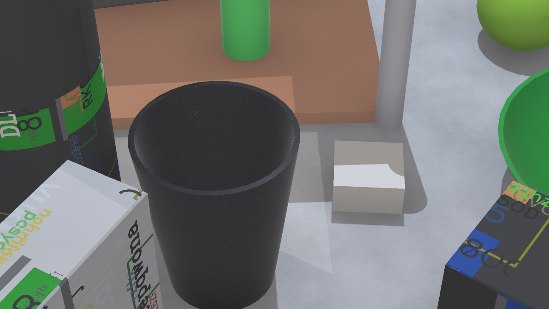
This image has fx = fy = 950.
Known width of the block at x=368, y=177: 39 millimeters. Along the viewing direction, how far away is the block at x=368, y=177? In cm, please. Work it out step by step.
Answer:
Physical size = 3.9 cm, as given
Opposite edges: (332, 175), (404, 178)
Size in the image = sqrt((404 - 332)^2 + (178 - 175)^2) = 72 px
Depth = focal length * physical size / size in the image = 950 * 3.9 / 72 = 51.5 cm
